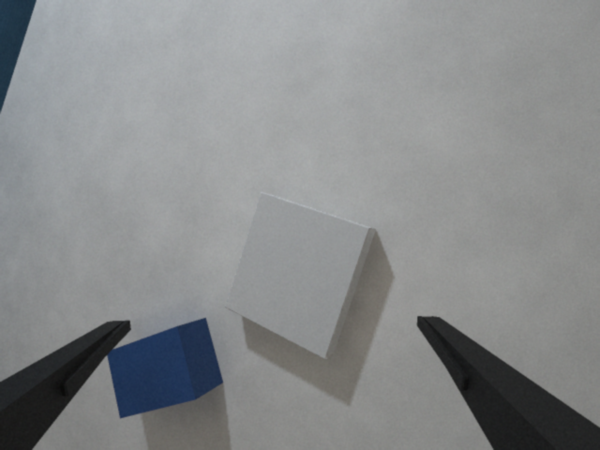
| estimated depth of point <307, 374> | 0.245 m |
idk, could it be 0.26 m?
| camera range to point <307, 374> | 0.245 m |
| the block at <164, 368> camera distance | 0.255 m |
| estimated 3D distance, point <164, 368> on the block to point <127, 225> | 0.145 m |
